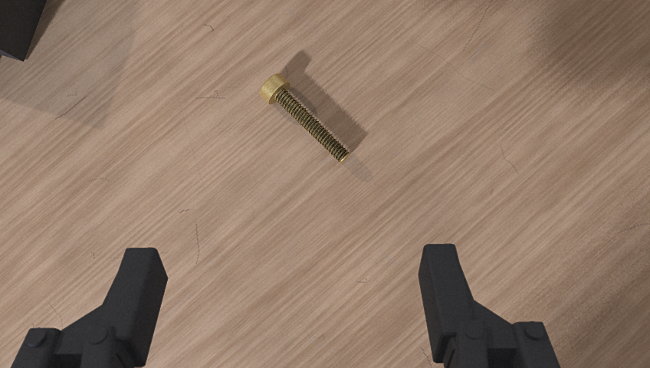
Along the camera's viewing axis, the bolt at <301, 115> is 10 in out.
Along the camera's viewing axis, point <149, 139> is 10 in out.
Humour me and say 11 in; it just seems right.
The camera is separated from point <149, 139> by 10 in.
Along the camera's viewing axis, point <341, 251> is 10 in out.
